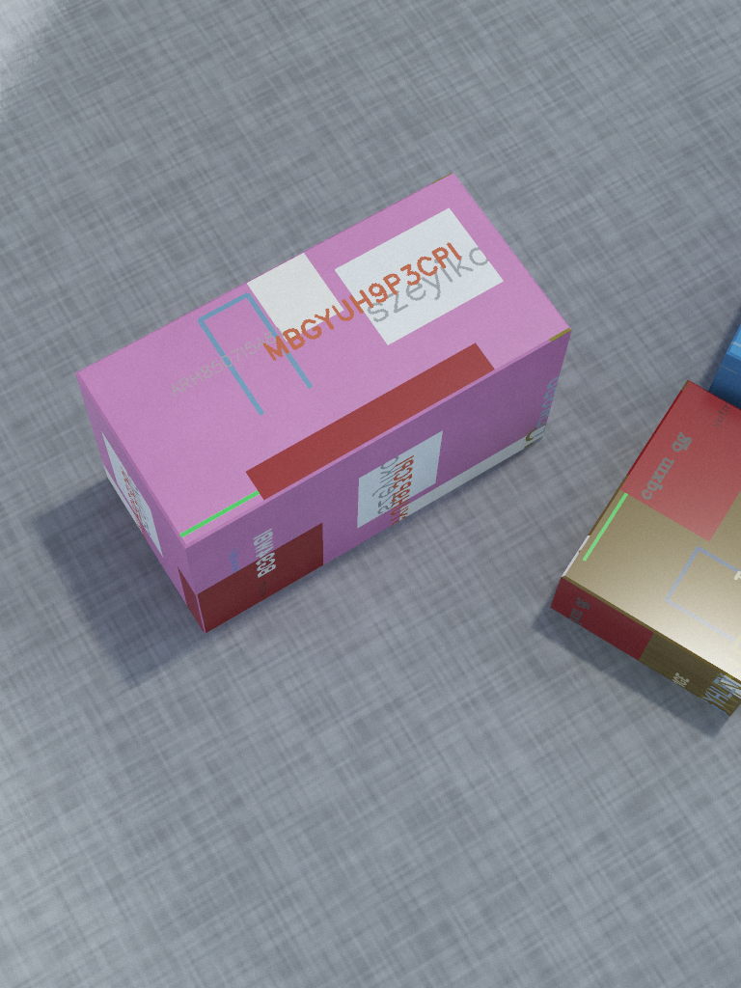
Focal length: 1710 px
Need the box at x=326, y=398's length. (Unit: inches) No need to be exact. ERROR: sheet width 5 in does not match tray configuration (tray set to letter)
6 in

